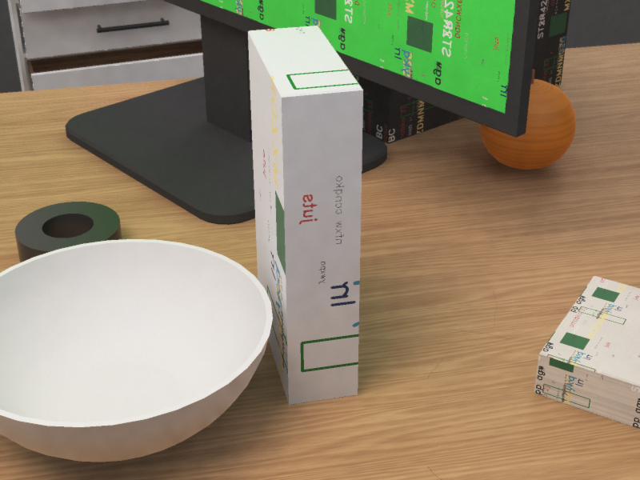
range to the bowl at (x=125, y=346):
56 centimeters
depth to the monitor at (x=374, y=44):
62 centimeters
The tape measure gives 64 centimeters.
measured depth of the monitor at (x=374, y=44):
64 centimeters
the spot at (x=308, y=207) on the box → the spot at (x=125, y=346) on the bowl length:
16 centimeters
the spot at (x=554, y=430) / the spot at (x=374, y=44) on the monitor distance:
26 centimeters
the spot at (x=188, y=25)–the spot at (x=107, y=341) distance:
207 centimeters
